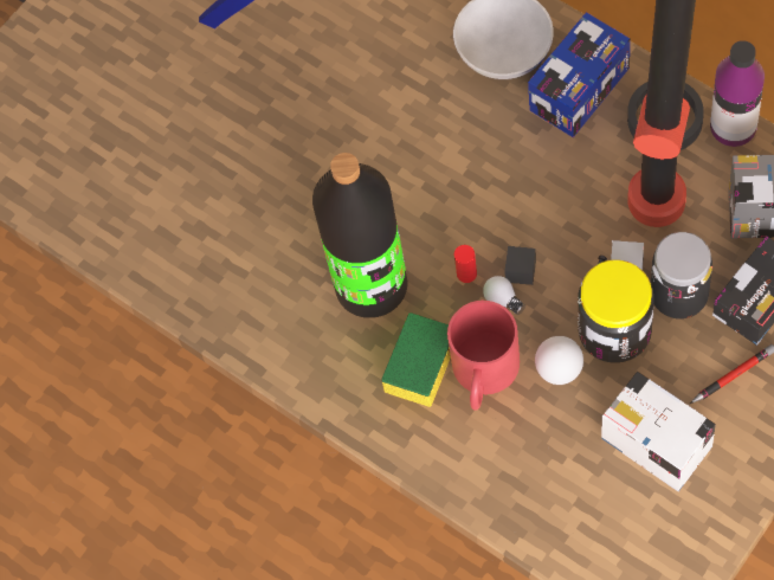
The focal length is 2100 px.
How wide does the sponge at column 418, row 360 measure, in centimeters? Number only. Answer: 6
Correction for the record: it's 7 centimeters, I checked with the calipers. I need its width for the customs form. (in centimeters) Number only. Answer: 7
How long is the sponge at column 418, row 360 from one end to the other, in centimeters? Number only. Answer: 11
